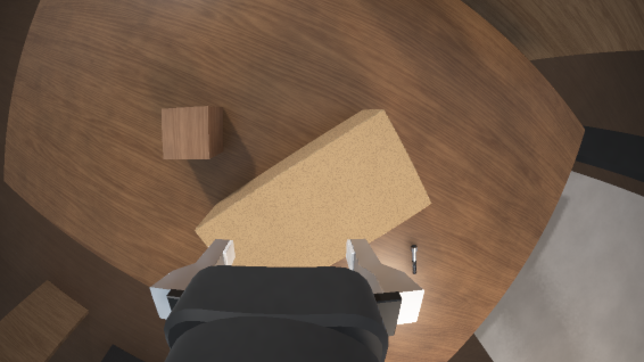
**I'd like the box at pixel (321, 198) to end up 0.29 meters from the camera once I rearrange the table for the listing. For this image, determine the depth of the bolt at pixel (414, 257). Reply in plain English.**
Depth: 0.325 meters.

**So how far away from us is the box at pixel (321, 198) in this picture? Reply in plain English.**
0.223 meters from the camera.

